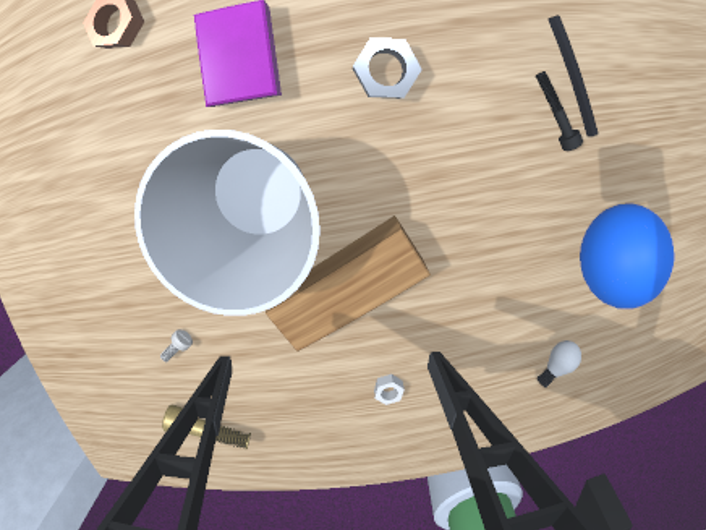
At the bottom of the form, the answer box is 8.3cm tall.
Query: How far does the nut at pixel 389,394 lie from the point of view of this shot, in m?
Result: Approximately 0.286 meters
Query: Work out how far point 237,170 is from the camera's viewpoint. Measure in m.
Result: Approximately 0.222 meters
